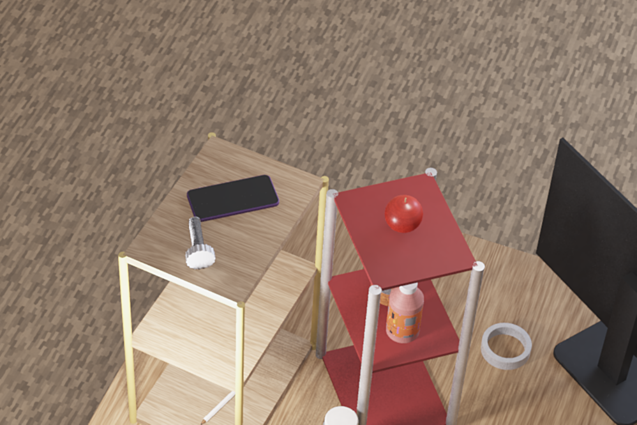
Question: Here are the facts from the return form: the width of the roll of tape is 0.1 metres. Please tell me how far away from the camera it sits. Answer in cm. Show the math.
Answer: Real span = 10.0 cm (from the question)
Edge pixels: (482, 341), (530, 351)
Span in the image = √((530 − 482)² + (351 − 341)²) = 49 px
Focal length ≈ 1710 px
Distance from the camera = focal length × real span ÷ span in the image = 1710 × 10.0 ÷ 49 = 349.0 cm
